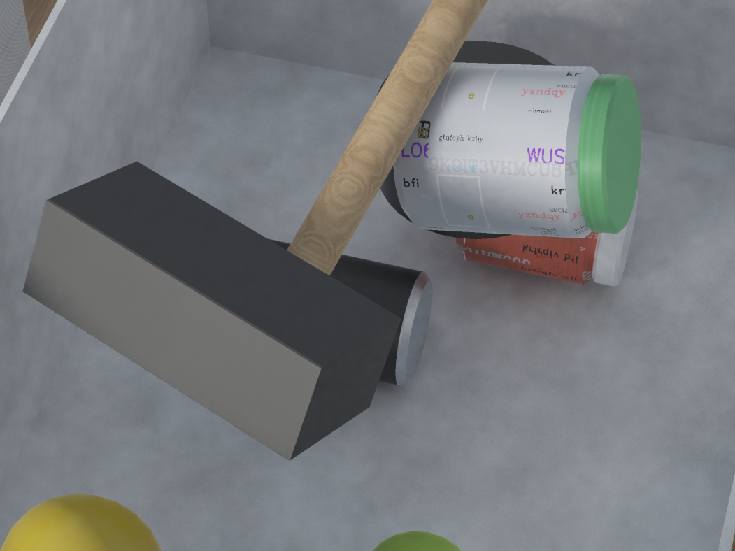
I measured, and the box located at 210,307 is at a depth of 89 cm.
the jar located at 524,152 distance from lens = 97 cm
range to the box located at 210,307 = 89 cm
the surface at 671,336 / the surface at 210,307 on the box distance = 32 cm
